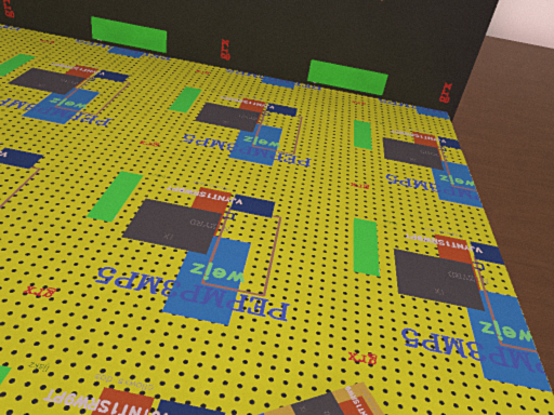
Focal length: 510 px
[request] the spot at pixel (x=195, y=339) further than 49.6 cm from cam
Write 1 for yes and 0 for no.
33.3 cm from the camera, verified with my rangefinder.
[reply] 0
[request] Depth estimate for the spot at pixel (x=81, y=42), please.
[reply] 73.6 cm
